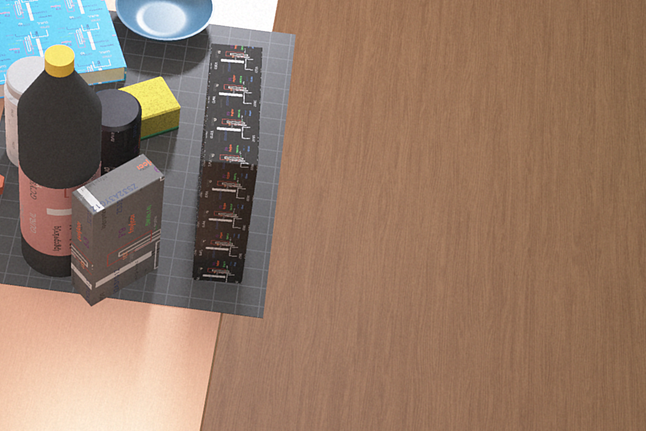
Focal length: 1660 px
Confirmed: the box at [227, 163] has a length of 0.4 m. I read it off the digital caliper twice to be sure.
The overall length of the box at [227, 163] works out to 0.4 m.
